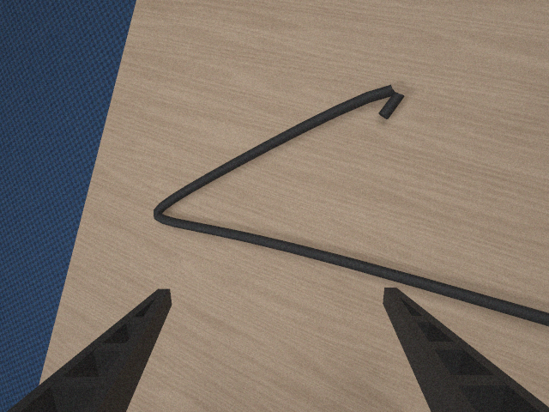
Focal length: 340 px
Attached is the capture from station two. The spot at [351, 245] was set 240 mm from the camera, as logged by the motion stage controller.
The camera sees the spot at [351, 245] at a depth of 240 mm.
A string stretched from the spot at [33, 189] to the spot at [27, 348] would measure 965 mm.
